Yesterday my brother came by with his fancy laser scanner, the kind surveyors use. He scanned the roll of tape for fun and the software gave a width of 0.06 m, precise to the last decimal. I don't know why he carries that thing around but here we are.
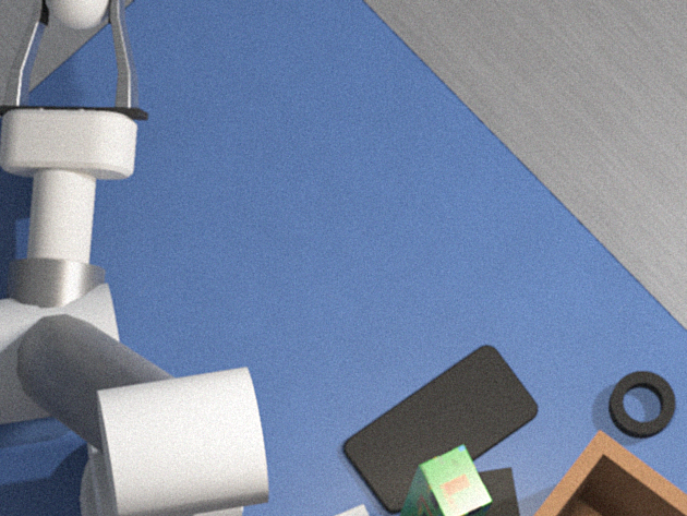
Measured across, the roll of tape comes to 0.06 m.
